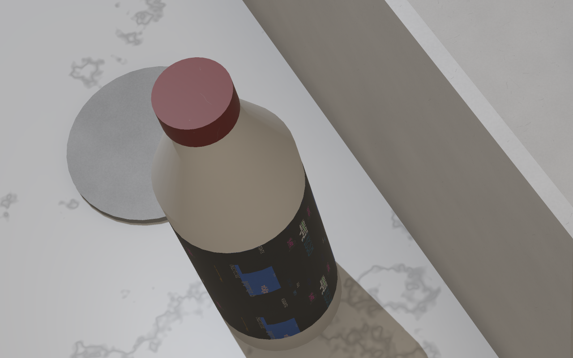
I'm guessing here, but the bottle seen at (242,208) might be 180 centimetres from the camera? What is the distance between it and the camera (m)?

0.535

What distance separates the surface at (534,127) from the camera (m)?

0.68

